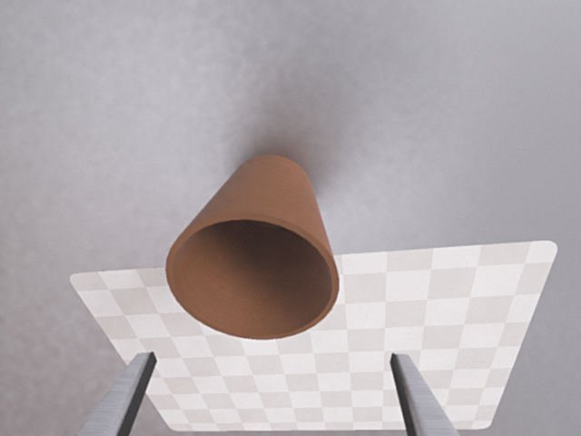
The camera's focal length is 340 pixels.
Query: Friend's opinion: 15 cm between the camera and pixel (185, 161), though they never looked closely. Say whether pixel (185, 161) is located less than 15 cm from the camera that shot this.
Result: No.
